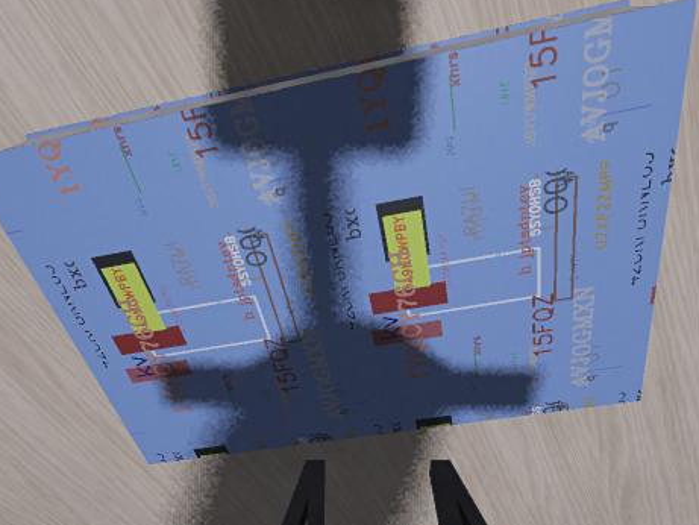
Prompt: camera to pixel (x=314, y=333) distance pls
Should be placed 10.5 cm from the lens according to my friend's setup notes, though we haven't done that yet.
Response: 15.8 cm

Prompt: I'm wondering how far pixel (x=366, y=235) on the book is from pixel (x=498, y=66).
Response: 5.8 cm

